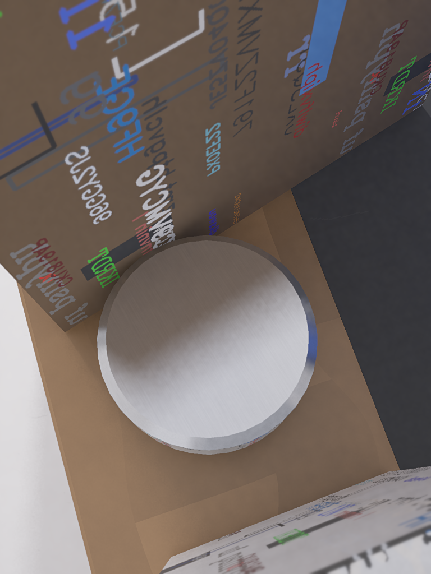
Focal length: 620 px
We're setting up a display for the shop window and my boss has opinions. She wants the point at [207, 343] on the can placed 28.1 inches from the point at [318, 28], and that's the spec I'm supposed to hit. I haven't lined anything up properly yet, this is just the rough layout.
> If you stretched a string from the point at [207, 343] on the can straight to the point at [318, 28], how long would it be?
4.5 inches
